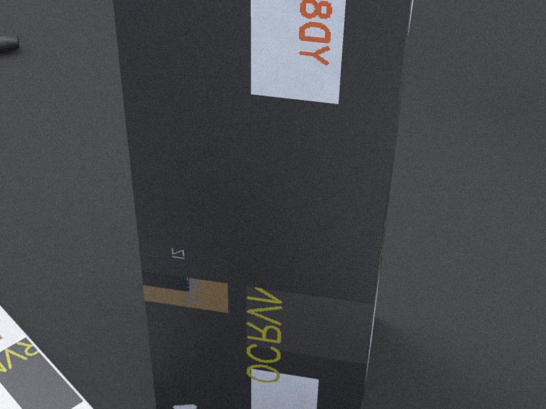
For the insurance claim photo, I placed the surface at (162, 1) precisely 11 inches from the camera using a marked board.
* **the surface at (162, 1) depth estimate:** 11 inches
